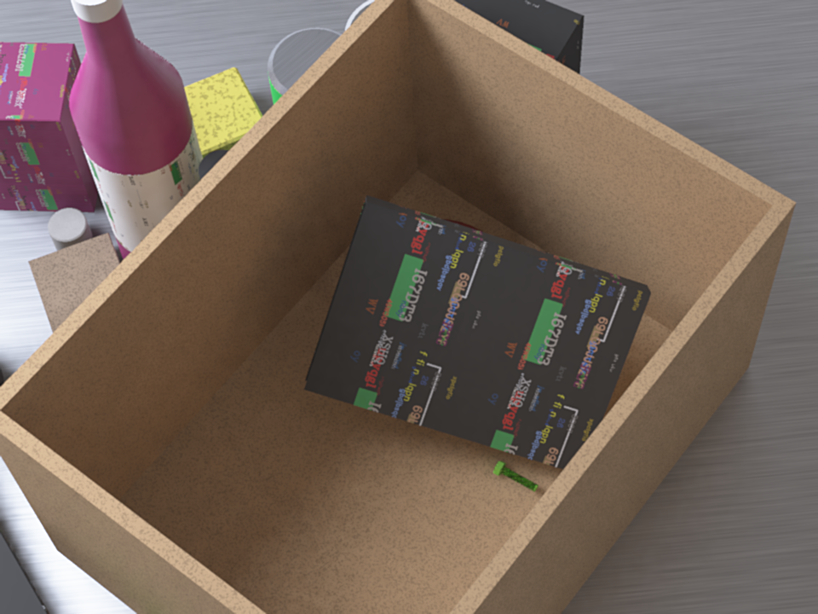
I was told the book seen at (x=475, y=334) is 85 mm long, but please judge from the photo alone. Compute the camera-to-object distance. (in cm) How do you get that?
Actual size ≈ 19.9 cm
Edges: (334, 291), (616, 382)
Size in pixels = sqrt((616 - 334)^2 + (382 - 291)^2) = 296 px
Focal length ≈ 1770 px
Distance = focal length * actual size / size in pixels = 1770 * 19.9 / 296 = 119.0 cm
